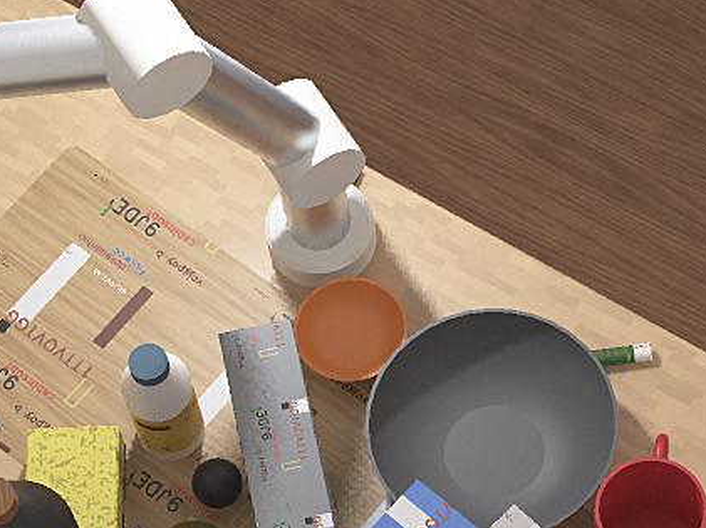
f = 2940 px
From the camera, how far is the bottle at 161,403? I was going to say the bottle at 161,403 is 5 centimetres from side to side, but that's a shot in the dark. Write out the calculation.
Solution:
Actual size ≈ 5.1 cm
Opposite edges: (130, 411), (193, 390)
Size in pixels = sqrt((193 - 130)^2 + (411 - 390)^2) = 66 px
Distance from the camera = focal length * actual size / size in pixels = 2940 * 5.1 / 66 = 227.2 cm
